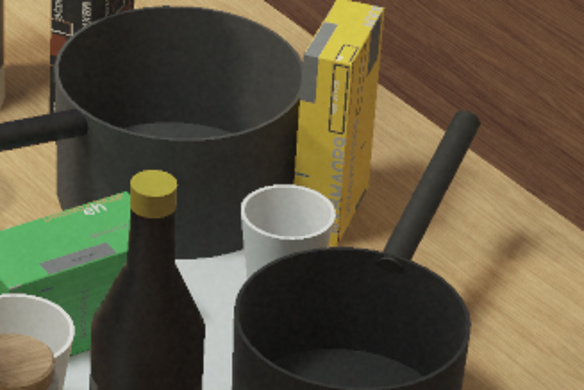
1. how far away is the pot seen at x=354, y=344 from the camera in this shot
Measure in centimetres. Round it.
223
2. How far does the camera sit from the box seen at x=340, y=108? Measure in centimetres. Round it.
228
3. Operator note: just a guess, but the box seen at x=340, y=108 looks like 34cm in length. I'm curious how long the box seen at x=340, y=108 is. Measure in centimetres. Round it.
16
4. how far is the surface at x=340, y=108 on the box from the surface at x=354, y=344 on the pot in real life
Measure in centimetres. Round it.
19
